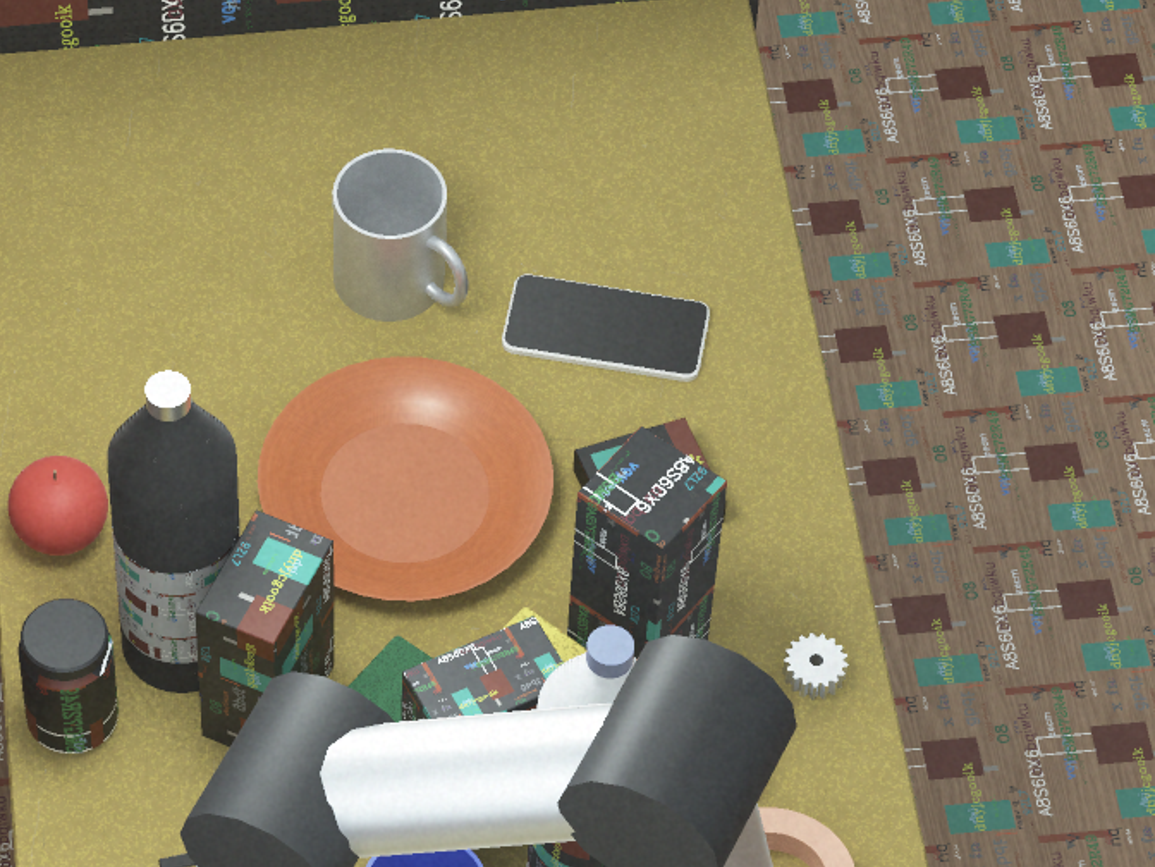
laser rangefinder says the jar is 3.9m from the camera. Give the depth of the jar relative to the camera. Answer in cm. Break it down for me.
Depth: about 390.0 cm (as stated)
So the depth is 390.0 cm.
